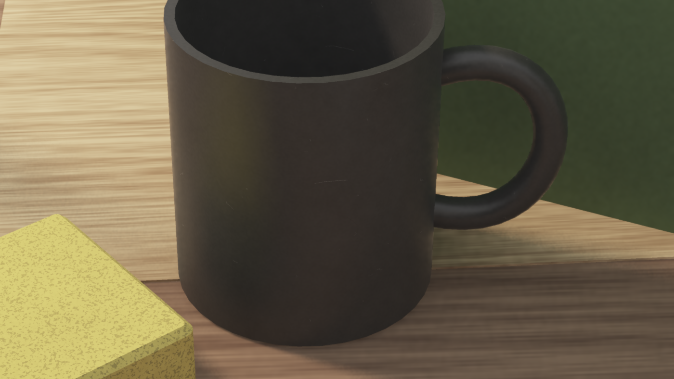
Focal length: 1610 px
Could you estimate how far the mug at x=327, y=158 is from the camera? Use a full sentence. The z-distance from the camera to the mug at x=327, y=158 is 420 mm.
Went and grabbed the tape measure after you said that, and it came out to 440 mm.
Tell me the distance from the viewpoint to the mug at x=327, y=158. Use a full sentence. The mug at x=327, y=158 sits 440 mm from the camera.
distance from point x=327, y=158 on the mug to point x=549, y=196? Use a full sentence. Point x=327, y=158 on the mug and point x=549, y=196 are 124 mm apart.
